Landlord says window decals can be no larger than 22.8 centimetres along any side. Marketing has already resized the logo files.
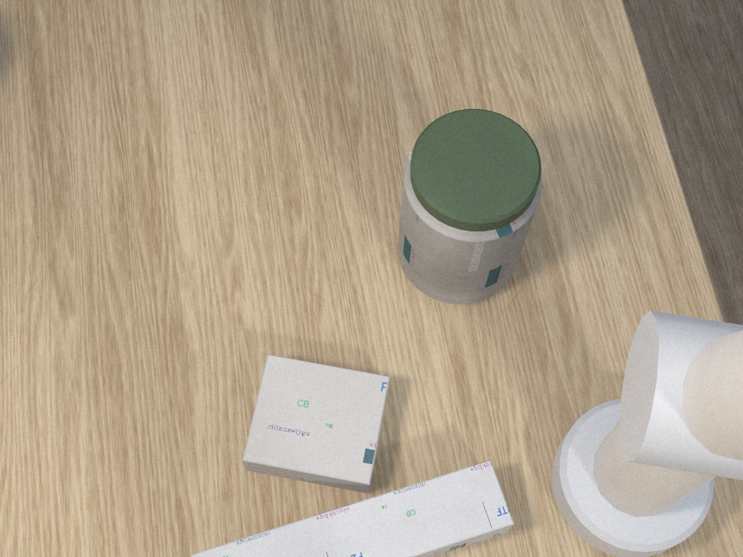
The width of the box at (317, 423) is 8.2 centimetres.
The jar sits 61.4 centimetres from the camera.
